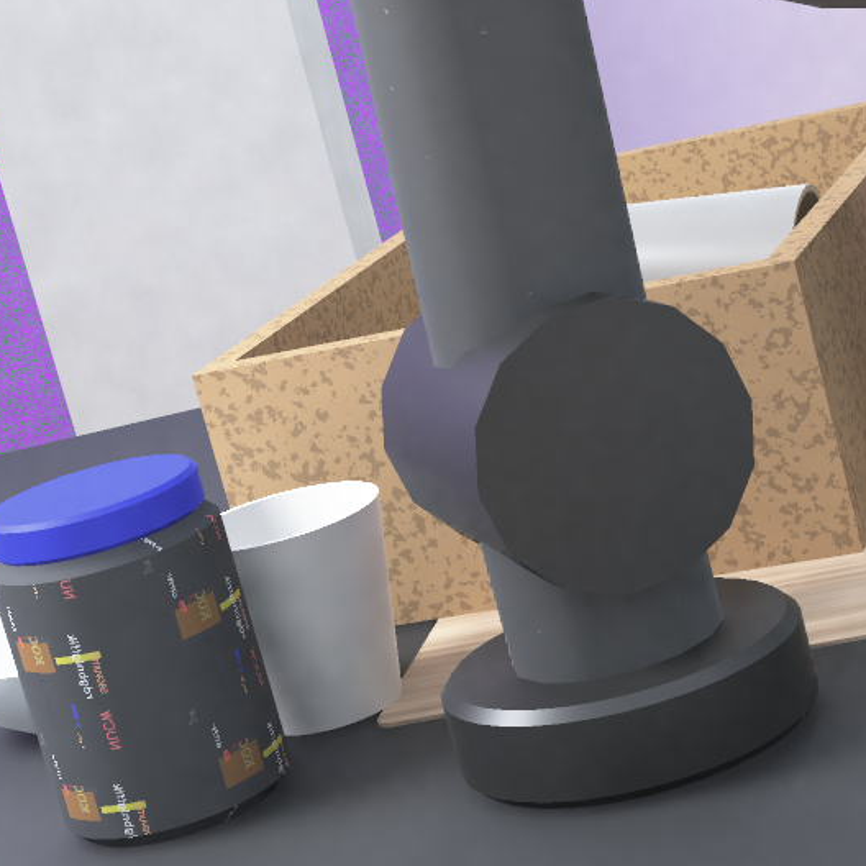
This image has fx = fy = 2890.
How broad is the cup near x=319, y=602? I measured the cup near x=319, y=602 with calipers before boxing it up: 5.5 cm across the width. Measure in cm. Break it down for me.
True span: about 5.5 cm, as given
Answer: 5.5 cm
